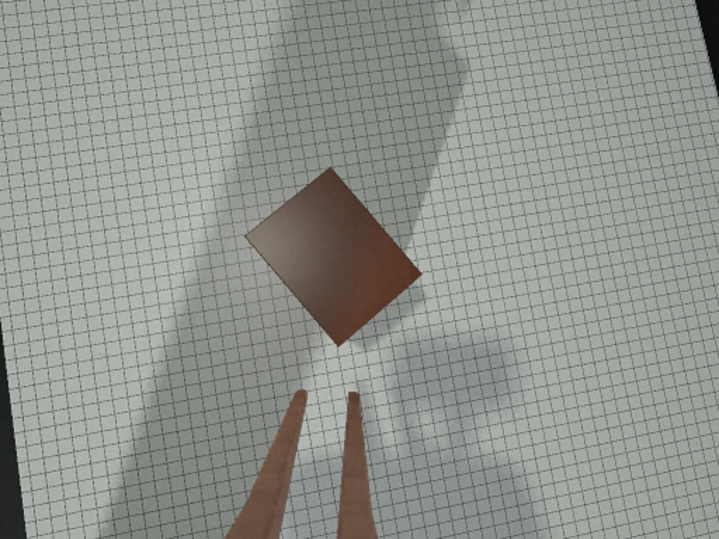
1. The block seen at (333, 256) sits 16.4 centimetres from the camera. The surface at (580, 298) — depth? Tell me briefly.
The depth is 24.5 centimetres.
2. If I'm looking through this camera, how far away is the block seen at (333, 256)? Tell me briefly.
It's 16.4 centimetres away.
